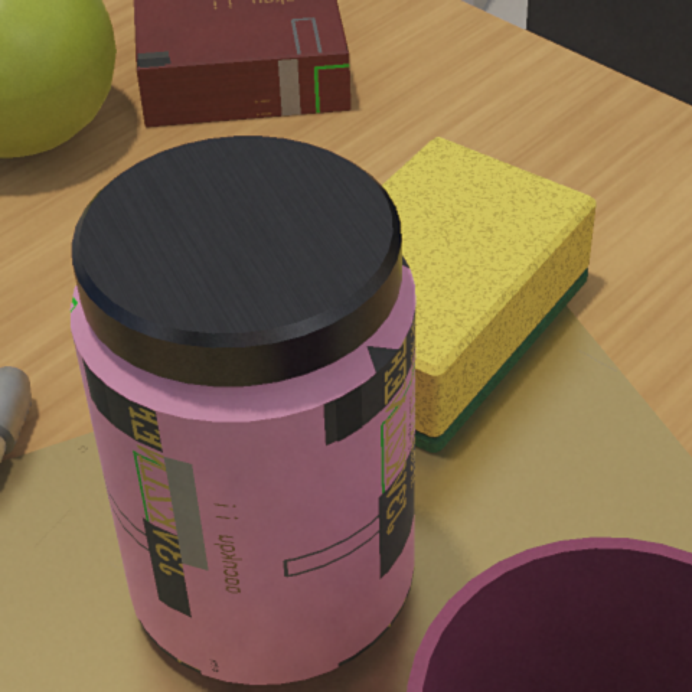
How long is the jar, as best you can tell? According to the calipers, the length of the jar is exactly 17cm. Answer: 17cm
